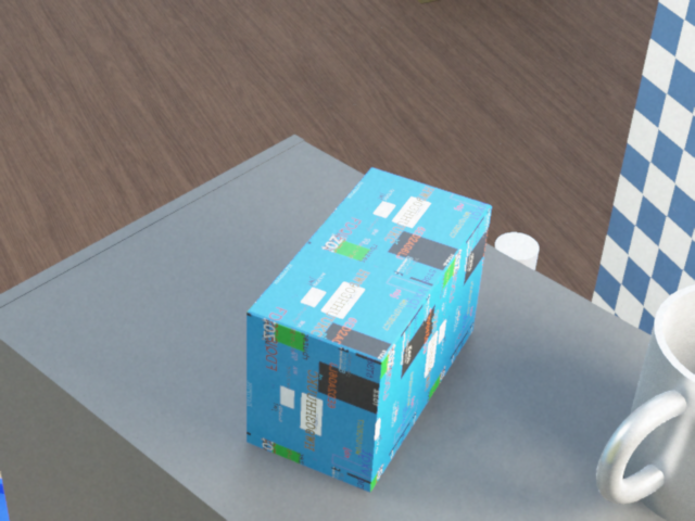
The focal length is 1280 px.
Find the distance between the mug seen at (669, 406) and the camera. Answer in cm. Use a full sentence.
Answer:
The z-distance from the camera to the mug seen at (669, 406) is 49 centimetres.
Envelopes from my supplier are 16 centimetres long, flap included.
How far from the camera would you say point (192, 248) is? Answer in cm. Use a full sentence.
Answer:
Point (192, 248) is at a depth of 66 centimetres.
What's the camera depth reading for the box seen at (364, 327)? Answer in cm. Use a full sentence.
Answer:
In camera coordinates, the box seen at (364, 327) has a depth of 51 centimetres.
